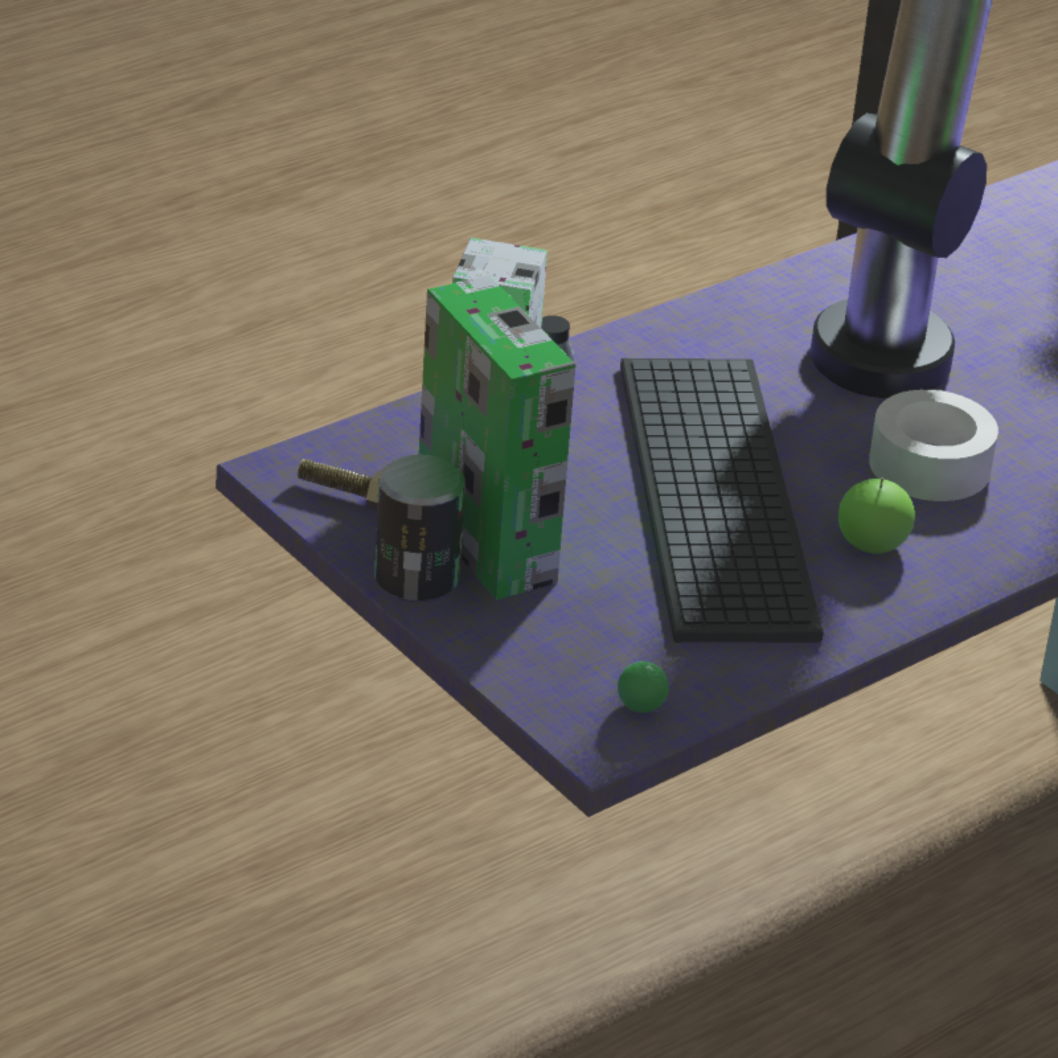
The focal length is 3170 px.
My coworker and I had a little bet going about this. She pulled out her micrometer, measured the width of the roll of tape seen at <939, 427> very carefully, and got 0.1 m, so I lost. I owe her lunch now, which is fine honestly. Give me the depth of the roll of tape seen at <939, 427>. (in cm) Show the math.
True size = 10.0 cm (from the question)
Opposite edges: (873, 435), (993, 455)
Apparent size = √((993 - 873)² + (455 - 435)²) = 122 px
Depth = focal length · true size / apparent size = 3170 · 10.0 / 122 = 259.8 cm
